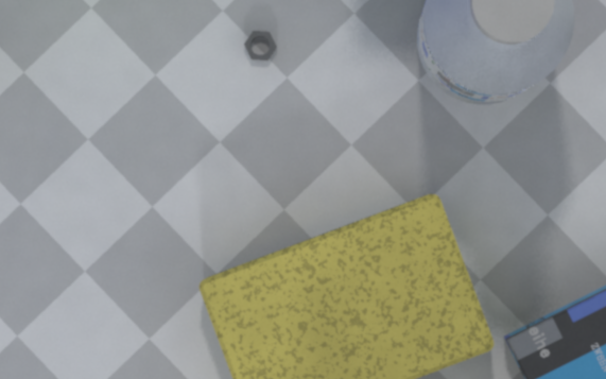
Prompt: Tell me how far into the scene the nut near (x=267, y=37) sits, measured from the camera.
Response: approximately 45.6 inches

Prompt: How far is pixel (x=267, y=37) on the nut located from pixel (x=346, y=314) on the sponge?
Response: approximately 5.2 inches

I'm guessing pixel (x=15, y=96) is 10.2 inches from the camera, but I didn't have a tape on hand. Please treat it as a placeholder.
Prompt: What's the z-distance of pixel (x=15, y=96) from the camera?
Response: approximately 46 inches

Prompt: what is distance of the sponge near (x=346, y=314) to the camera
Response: approximately 44.3 inches

